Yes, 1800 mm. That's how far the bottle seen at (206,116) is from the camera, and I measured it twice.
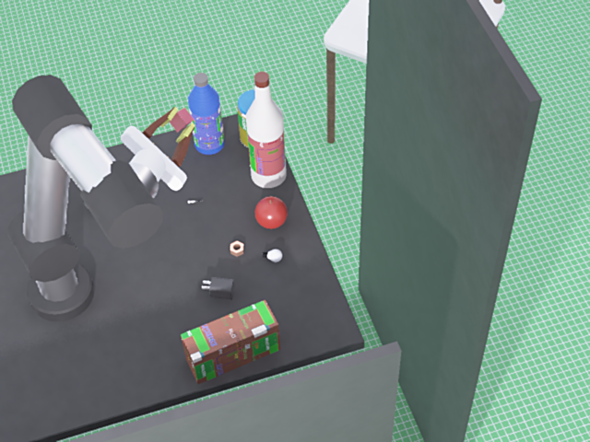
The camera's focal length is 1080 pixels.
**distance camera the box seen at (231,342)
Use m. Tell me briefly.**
It's 1.57 metres away.

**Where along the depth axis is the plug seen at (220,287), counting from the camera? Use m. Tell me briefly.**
Depth: 1.68 metres.

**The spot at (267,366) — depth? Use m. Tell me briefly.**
1.63 metres.

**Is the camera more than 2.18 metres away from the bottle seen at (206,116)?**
No

